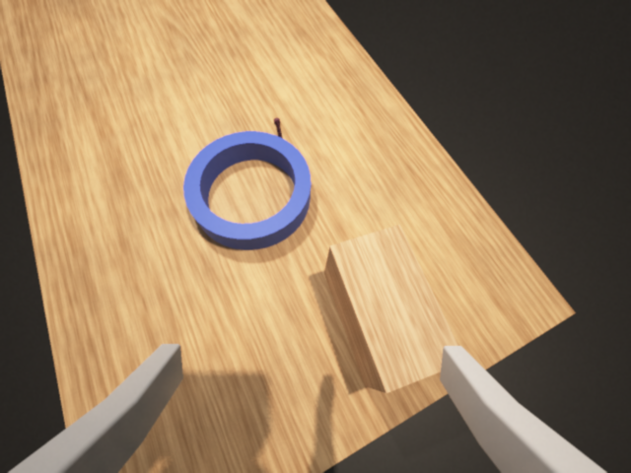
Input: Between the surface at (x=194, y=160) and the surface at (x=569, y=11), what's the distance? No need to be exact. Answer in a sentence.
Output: Taking depth into account, the surface at (x=194, y=160) and the surface at (x=569, y=11) are 19 in apart.
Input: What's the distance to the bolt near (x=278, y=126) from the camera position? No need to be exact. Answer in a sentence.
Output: Measured from the camera, the bolt near (x=278, y=126) is 12 in away.
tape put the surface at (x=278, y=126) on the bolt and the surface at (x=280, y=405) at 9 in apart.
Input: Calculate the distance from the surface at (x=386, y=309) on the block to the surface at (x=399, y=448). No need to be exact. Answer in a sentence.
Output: A string stretched from the surface at (x=386, y=309) on the block to the surface at (x=399, y=448) would measure 4 in.
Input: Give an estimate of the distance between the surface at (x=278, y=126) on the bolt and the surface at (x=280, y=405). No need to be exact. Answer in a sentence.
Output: The straight-line distance between the surface at (x=278, y=126) on the bolt and the surface at (x=280, y=405) is 9 in.
